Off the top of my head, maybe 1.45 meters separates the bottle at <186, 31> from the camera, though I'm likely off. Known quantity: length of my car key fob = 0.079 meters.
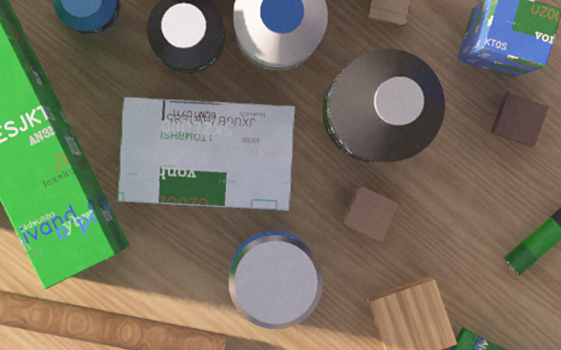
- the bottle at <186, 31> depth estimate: 1.61 meters
